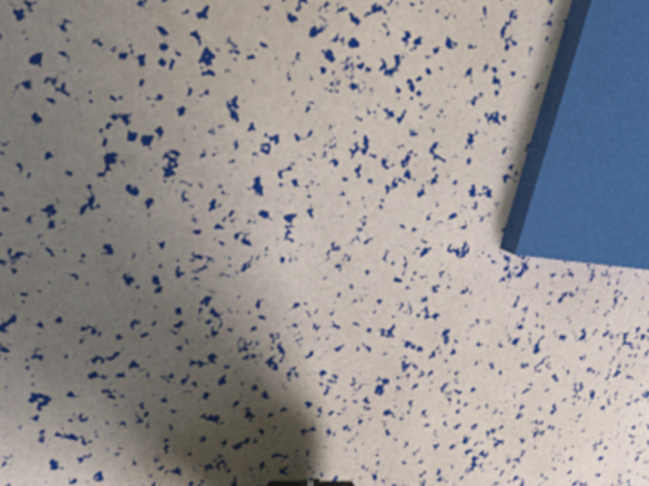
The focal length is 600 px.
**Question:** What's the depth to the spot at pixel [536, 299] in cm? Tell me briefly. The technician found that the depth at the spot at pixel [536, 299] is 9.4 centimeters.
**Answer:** 9.4 centimeters.

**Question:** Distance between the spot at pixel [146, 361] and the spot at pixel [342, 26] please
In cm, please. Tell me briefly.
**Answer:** I get 4.5 centimeters.

